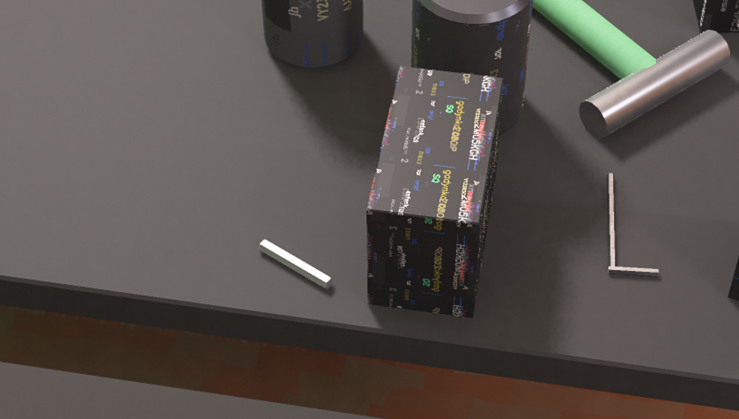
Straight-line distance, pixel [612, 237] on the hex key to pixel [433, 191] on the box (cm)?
roughly 14.3 centimetres

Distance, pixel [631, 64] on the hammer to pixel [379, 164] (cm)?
roughly 22.9 centimetres

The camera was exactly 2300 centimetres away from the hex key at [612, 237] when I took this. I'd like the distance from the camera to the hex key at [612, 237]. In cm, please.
Roughly 96.3 centimetres. The 2300 centimetres figure must have the wrong number or unit.

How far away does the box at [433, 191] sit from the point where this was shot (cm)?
roughly 87.9 centimetres

